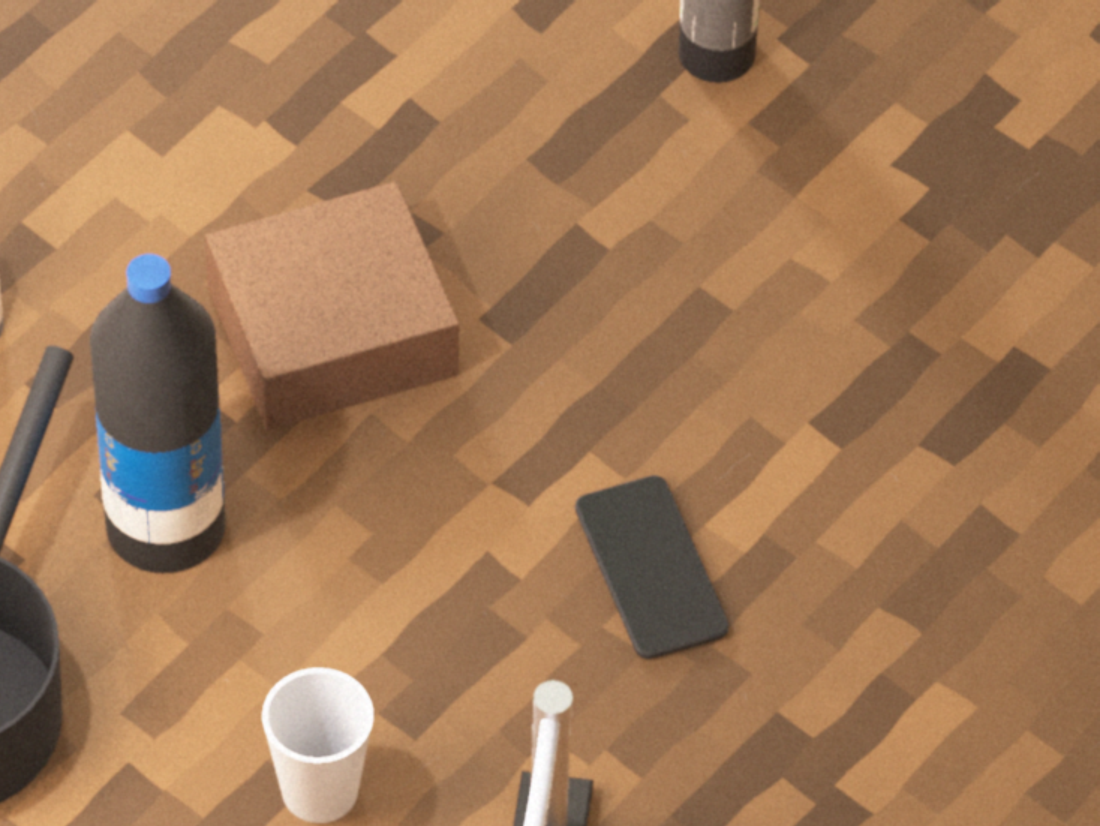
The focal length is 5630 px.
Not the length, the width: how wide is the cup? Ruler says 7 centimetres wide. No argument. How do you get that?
True span ≈ 7.0 cm (as stated)
There's nothing to calculate: the width is 7.0 cm.
